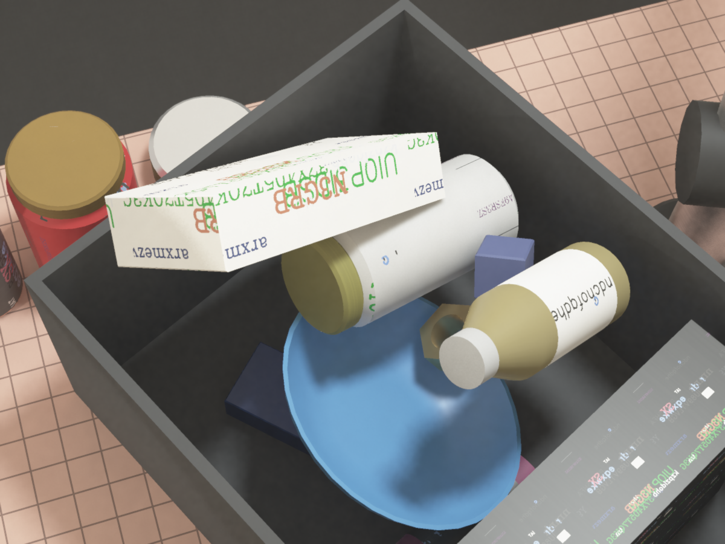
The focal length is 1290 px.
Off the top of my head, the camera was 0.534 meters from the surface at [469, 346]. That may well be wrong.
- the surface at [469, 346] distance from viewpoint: 0.673 meters.
